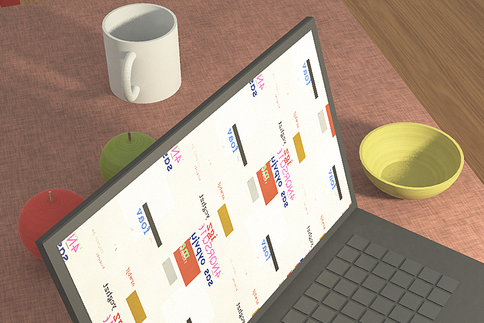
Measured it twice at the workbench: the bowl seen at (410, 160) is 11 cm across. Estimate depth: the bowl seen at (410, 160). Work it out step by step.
Actual span ≈ 11.0 cm (as stated)
Edge pixels: (360, 161), (463, 161)
Apparent span = 463 - 360 = 103 px
Focal length ≈ 920 px
Depth = focal length * actual span / apparent span = 920 * 11.0 / 103 = 98.3 cm
